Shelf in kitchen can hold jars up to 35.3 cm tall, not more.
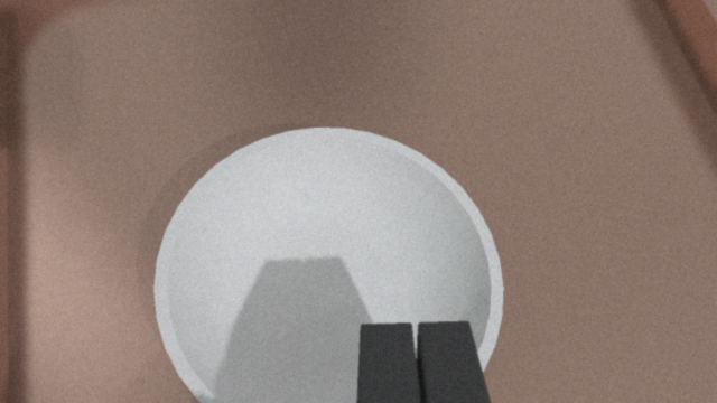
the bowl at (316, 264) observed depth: 18.5 cm
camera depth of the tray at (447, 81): 22.3 cm
